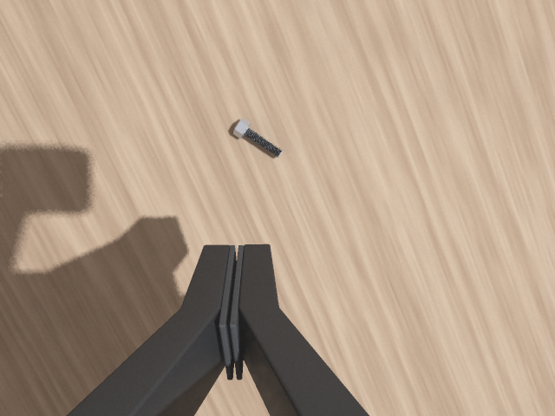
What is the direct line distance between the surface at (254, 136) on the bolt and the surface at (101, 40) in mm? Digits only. 84
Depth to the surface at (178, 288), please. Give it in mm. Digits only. 184
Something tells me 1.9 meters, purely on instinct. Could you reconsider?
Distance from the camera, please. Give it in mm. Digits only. 184
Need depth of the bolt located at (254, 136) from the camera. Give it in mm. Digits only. 169
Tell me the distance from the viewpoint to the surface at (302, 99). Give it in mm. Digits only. 172
